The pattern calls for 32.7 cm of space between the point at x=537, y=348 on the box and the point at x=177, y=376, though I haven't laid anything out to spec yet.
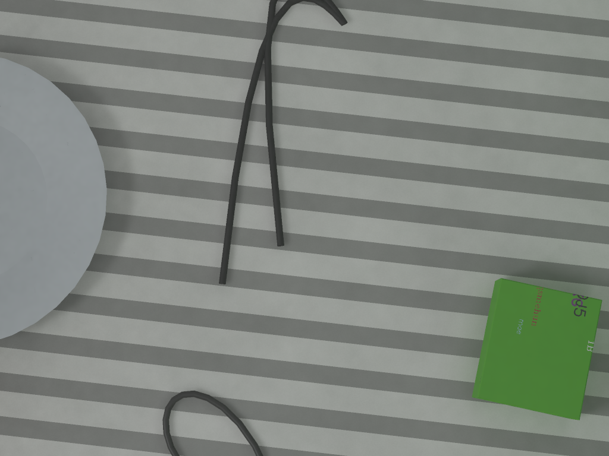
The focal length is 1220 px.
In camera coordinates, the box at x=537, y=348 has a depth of 84 cm.
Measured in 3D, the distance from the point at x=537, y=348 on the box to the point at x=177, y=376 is 25.3 cm.
